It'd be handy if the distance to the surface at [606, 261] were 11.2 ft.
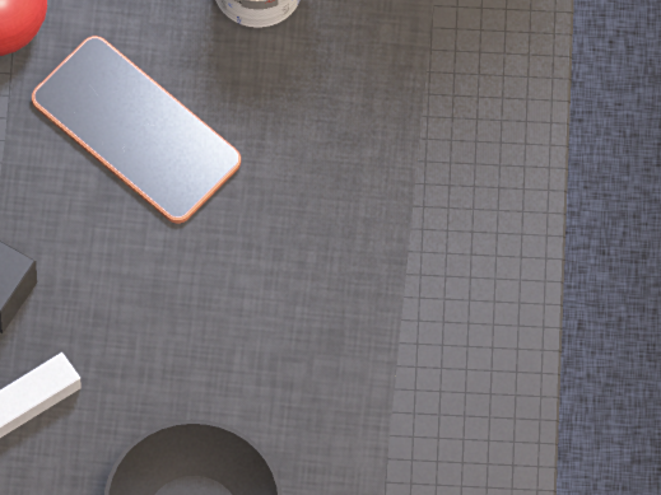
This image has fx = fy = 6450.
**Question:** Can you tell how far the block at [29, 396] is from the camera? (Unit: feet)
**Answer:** 14.7

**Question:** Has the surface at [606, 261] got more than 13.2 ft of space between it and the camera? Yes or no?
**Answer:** yes

